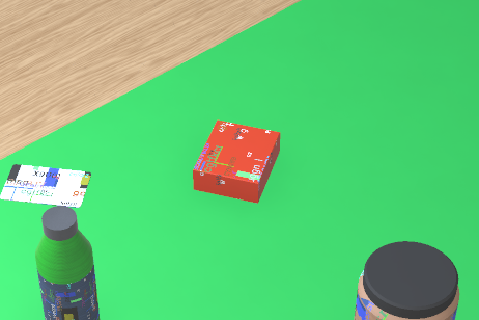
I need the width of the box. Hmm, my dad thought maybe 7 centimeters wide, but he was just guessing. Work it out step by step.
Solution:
Distance from the camera ≈ 127.4 cm
Edge pixels: (202, 153), (272, 168)
Span in pixels = √((272 − 202)² + (168 − 153)²) = 72 px
Focal length ≈ 1230 px
Actual span = distance from the camera × span in pixels / focal length = 127.4 × 72 / 1230 = 7.5 cm
